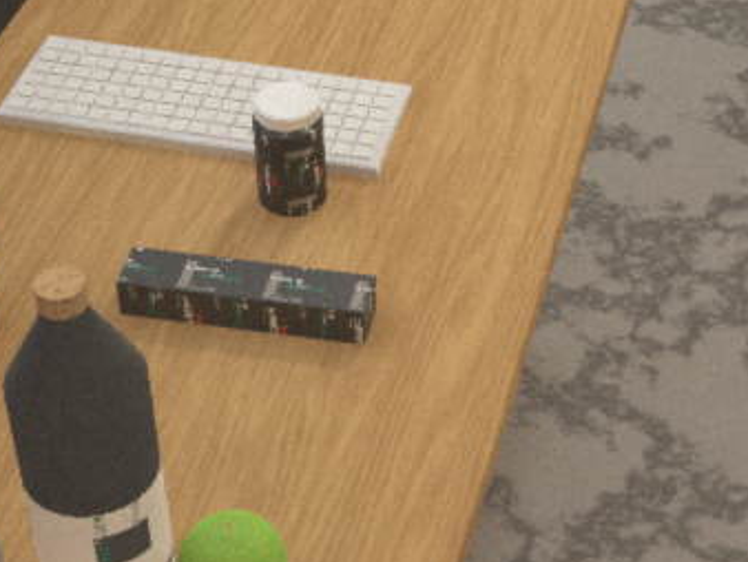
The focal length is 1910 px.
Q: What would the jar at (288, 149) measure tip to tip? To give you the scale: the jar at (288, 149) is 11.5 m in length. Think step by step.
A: 11.5 m can't be right, so I'll go by the picture.
Depth: about 162.1 cm
Edges: (286, 82), (292, 215)
Apparent size = sqrt((292 - 286)^2 + (215 - 82)^2) = 133 px
Physical size = depth * apparent size / focal length = 162.1 * 133 / 1910 = 11.3 cm
